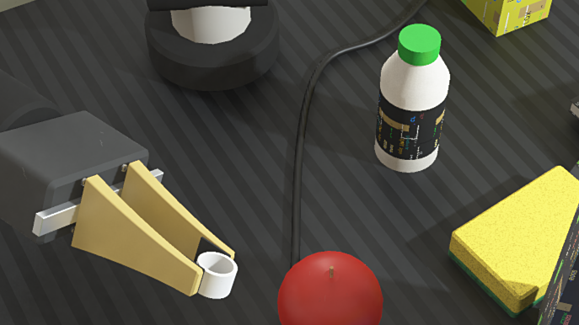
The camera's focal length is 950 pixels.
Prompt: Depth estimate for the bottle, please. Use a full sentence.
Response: The distance from the camera to the bottle is 69.6 cm.

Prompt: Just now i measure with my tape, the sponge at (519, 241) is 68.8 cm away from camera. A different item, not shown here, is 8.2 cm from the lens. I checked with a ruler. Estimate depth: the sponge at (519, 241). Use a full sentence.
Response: Measured from the camera, the sponge at (519, 241) is 68.8 cm away.

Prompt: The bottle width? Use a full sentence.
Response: Edge to edge, the bottle spans 4.9 cm.

